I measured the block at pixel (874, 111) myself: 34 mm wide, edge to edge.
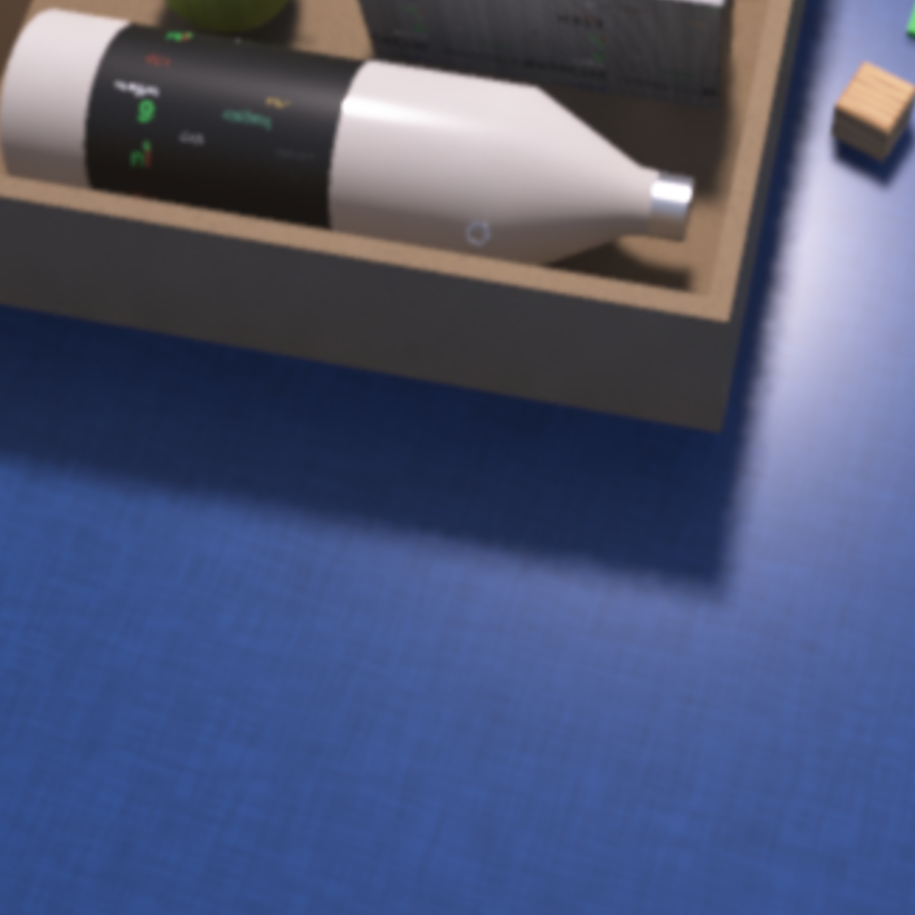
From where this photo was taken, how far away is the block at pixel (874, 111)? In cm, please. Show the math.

Real size = 3.4 cm (from the question)
Edges: (842, 95), (903, 125)
Apparent size = sqrt((903 - 842)**2 + (125 - 95)**2) = 68 px
Focal length ~ 1870 px
Depth = focal length * real size / apparent size = 1870 * 3.4 / 68 = 93.5 cm
